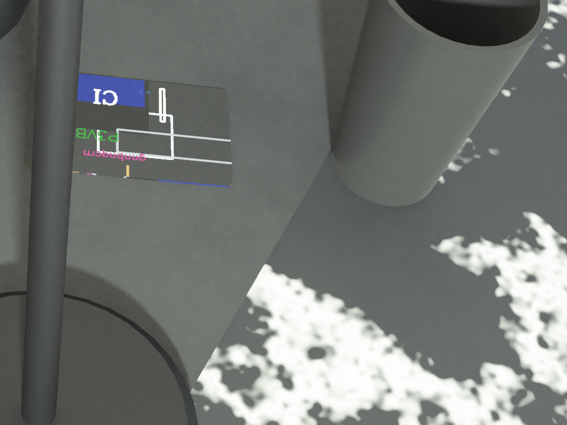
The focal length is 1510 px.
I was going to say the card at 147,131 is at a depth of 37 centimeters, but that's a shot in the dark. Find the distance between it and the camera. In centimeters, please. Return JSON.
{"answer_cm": 63.4}
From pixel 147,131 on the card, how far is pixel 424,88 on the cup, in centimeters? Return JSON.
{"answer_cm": 12.7}
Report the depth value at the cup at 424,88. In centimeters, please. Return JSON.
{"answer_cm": 57.4}
